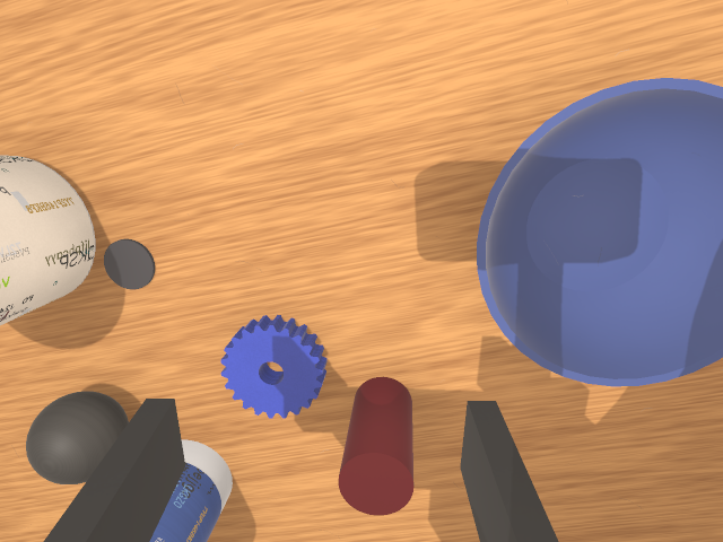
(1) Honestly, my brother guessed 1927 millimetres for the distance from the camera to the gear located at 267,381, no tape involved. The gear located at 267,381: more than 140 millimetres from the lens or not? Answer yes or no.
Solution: Yes.
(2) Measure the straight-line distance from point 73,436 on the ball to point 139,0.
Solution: 182 millimetres.
